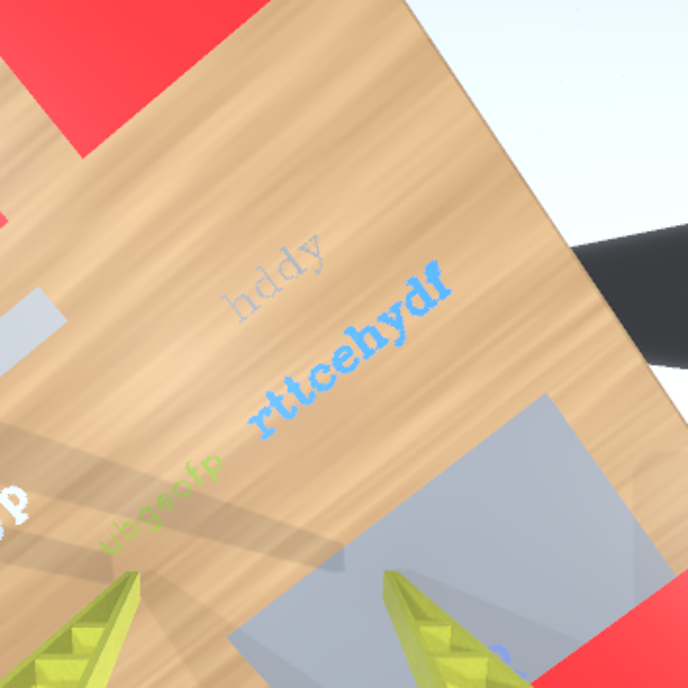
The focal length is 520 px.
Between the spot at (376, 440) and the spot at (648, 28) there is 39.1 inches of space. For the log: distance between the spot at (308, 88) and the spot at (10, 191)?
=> Straight line: 3.1 inches.
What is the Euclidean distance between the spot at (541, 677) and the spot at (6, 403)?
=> 6.7 inches
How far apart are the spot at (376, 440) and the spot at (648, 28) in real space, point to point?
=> Straight line: 39.1 inches.
